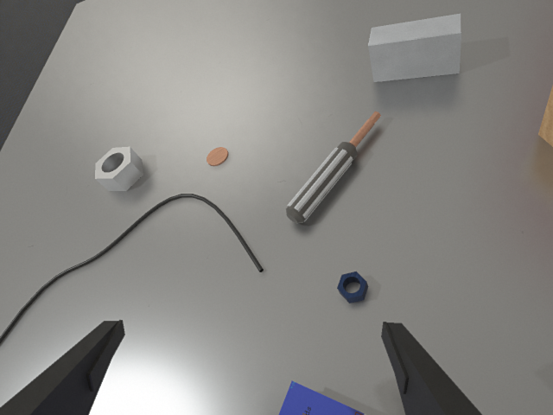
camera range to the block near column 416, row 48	305 mm
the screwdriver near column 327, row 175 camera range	280 mm
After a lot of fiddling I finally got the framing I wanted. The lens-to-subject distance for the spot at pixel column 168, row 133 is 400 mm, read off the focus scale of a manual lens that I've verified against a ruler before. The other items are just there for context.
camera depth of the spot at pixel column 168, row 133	400 mm
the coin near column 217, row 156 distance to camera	351 mm
